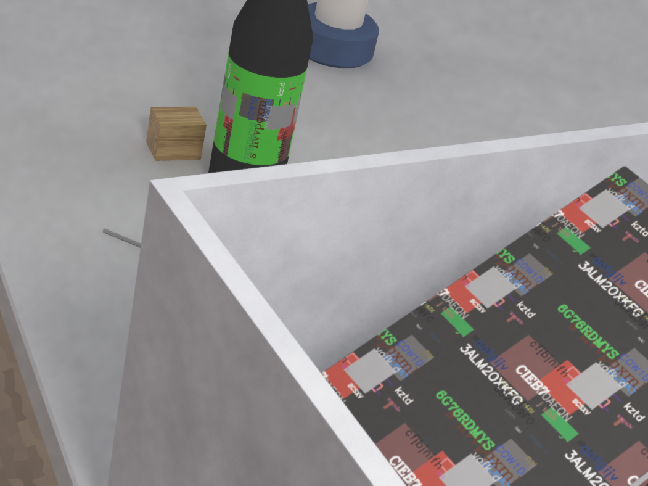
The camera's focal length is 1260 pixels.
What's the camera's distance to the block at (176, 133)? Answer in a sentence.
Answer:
It's roughly 100.2 cm from the lens.
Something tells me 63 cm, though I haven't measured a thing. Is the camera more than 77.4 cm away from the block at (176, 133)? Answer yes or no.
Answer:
yes
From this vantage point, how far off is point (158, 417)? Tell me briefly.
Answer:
Close to 60.1 cm.
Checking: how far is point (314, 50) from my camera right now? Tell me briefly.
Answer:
Somewhere near 121 cm.
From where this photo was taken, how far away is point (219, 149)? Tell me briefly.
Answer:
Approximately 96.5 cm.
